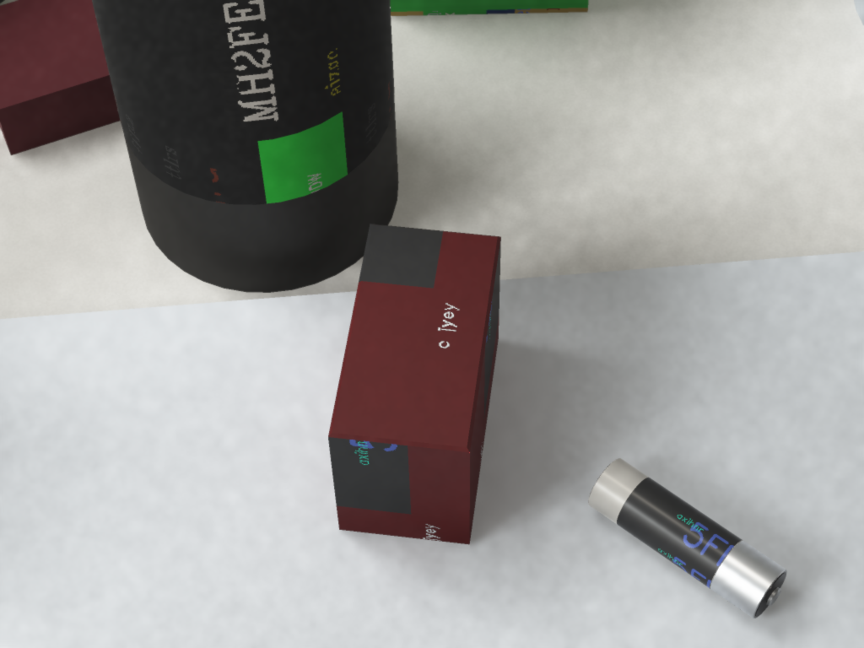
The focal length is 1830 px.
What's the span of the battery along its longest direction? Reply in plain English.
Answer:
Somewhere around 5.2 cm.
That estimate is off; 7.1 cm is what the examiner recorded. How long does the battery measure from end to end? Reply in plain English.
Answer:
7.1 cm end to end.
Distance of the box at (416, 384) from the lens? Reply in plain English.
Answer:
58.9 cm.
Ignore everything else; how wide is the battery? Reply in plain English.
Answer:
1.9 cm wide.
